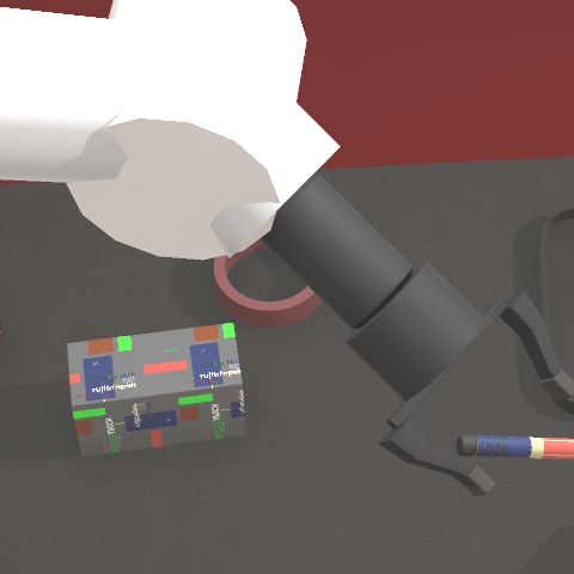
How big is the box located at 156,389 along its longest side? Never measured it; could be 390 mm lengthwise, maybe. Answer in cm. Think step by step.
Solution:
Depth ≈ 123.2 cm
Edge pixels: (70, 400), (240, 379)
Span in the image = √((240 − 70)² + (400 − 379)²) = 171 px
Focal length ≈ 1630 px
Real span = depth × span in the image ÷ focal length = 123.2 × 171 ÷ 1630 = 12.9 cm
